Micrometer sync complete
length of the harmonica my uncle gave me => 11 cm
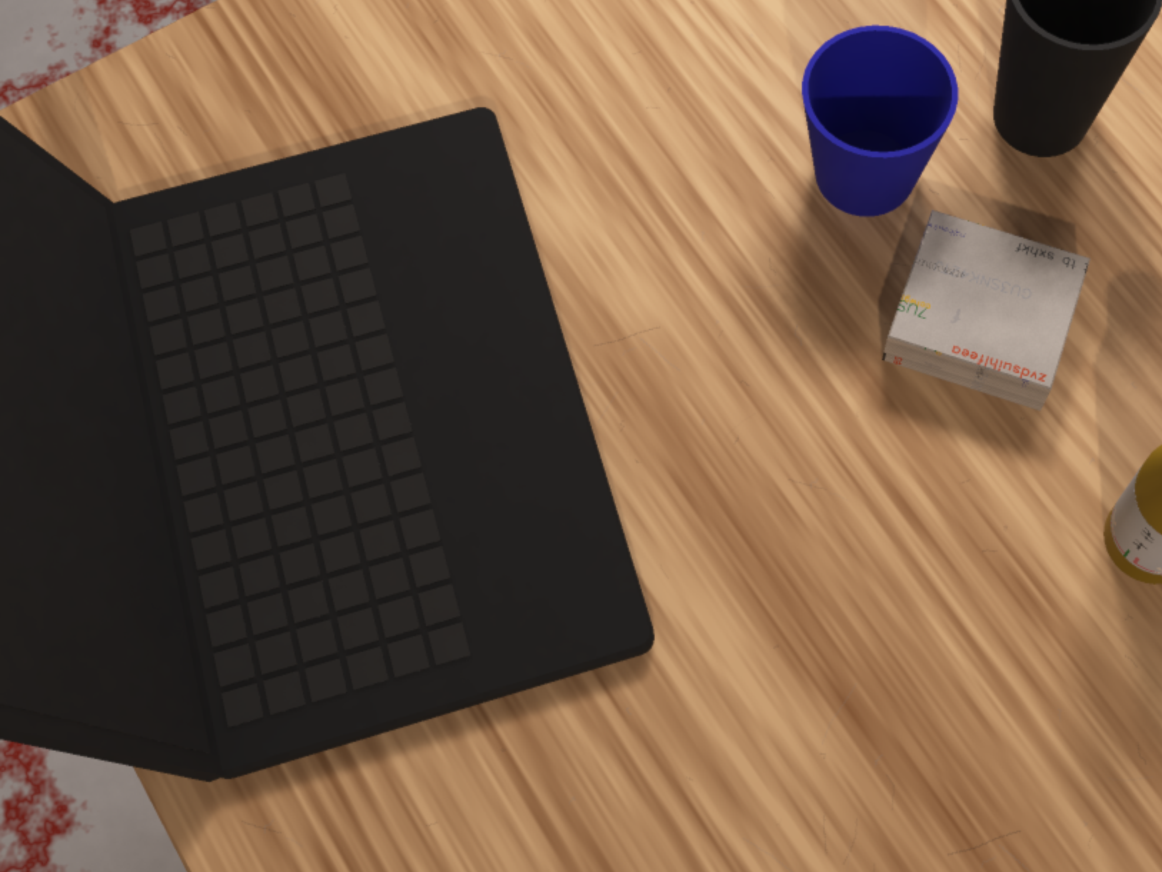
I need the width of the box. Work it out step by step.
Depth ~ 79.8 cm
Edges: (906, 285), (1066, 334)
Span in the image = sqrt((1066 - 906)**2 + (334 - 285)**2) = 167 px
Focal length ~ 1660 px
Physical span = depth * span in the image / focal length = 79.8 * 167 / 1660 = 8.0 cm
